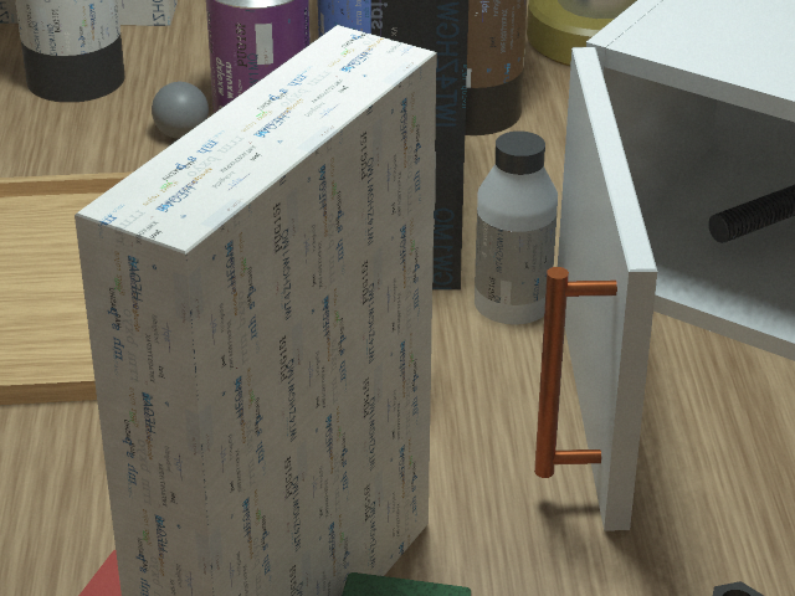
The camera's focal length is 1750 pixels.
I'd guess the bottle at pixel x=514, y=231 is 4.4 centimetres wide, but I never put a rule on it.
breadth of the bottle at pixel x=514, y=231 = 4.8 centimetres
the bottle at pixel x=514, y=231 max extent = 12.3 centimetres
